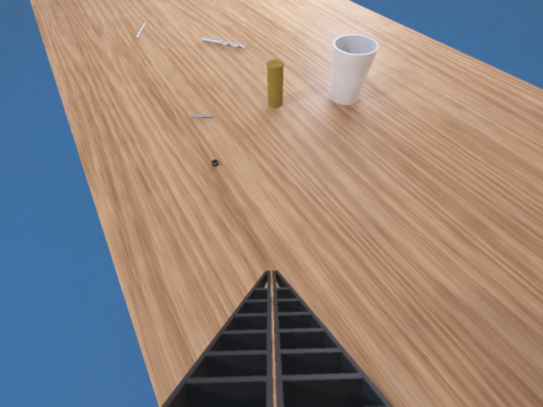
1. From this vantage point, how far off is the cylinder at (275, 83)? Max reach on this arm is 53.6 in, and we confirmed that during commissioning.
17.6 in
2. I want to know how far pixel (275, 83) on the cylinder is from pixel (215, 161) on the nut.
6.3 in
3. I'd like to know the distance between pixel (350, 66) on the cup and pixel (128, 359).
41.4 in
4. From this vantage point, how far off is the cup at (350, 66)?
16.8 in
